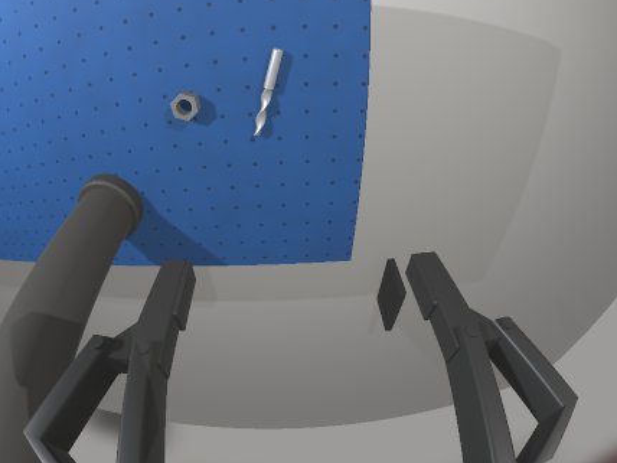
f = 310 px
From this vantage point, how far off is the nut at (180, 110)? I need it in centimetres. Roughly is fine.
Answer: 27
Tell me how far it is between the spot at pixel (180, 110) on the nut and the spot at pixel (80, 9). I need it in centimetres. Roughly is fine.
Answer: 16
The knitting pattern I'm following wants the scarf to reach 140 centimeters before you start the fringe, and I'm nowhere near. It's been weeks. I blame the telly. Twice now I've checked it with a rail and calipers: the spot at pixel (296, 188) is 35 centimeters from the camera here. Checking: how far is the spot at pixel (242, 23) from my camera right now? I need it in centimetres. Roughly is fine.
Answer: 23
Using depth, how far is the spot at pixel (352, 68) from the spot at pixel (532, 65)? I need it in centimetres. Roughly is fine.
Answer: 128
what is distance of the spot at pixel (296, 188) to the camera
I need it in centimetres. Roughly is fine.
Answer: 35
